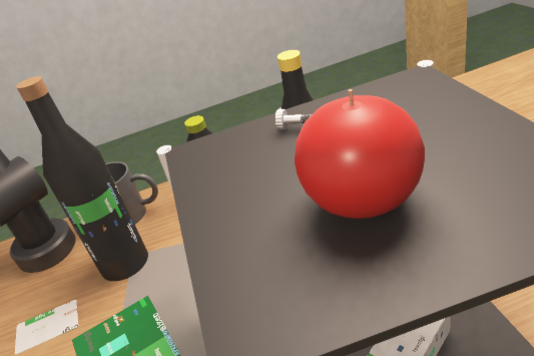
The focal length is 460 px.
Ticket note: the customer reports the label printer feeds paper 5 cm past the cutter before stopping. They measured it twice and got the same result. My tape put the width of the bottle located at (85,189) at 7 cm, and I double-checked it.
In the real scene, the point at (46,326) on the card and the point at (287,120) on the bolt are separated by 44 cm, point to point.
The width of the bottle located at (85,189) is 7 cm.
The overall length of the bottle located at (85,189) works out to 29 cm.
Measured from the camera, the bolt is 40 cm away.
